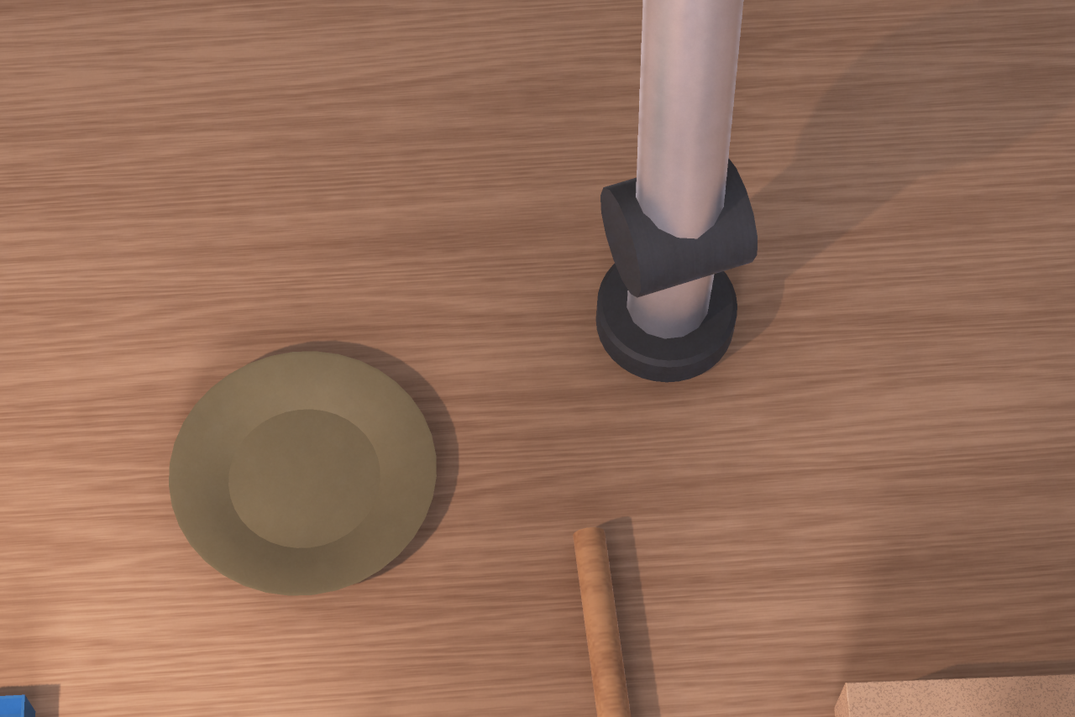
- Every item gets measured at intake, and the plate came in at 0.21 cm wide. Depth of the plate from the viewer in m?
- around 1.69 m
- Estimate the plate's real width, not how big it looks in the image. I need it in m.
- Roughly 0.21 m. The 0.21 cm figure must have the wrong number or unit.
